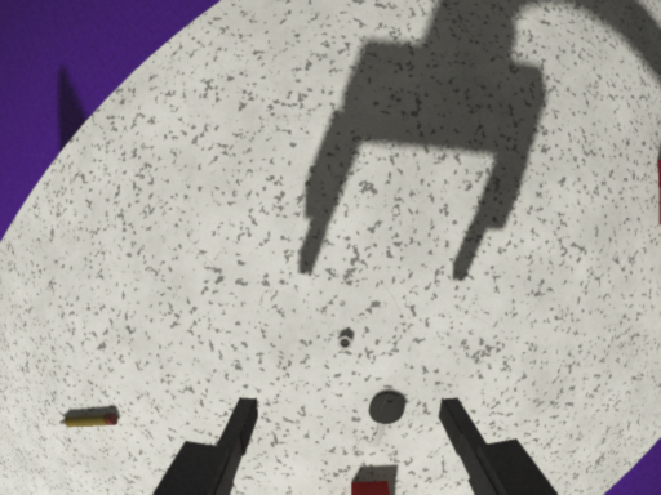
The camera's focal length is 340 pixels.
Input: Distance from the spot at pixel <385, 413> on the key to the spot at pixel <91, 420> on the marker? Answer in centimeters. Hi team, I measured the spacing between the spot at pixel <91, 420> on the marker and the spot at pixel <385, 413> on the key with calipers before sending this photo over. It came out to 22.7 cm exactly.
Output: 22.7 cm
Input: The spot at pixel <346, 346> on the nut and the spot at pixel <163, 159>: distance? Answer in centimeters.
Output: 16.3 cm
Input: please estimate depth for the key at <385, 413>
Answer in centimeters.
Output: 19.5 cm
